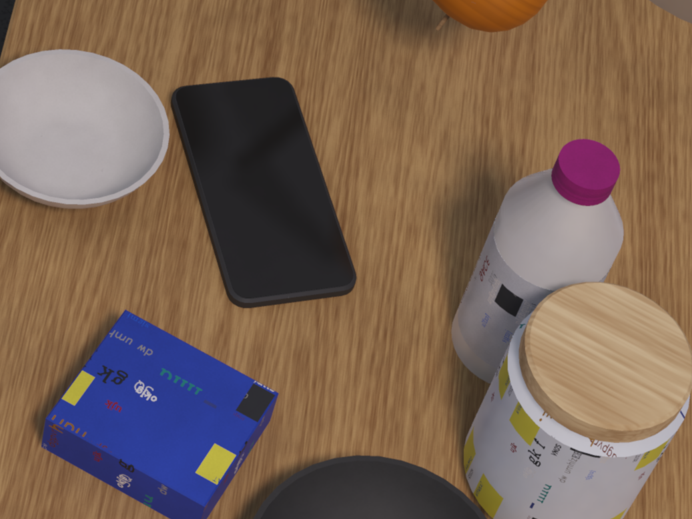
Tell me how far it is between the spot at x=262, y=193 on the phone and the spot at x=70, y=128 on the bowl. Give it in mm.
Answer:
109
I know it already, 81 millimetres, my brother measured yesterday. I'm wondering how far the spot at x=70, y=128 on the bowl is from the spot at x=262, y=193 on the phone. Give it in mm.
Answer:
81
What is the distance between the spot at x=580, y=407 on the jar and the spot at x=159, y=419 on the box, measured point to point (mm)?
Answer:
151
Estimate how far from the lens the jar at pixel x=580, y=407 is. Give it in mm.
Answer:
733
